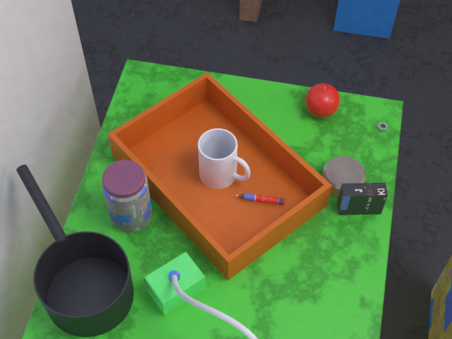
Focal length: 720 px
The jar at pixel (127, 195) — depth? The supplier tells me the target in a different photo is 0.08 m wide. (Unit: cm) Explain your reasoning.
True size ≈ 8.1 cm
Endpoints: (106, 201), (148, 190)
Size in the image = √((148 - 106)² + (201 - 190)²) = 43 px
Distance = focal length × true size / size in the image = 720 × 8.1 / 43 = 135.6 cm
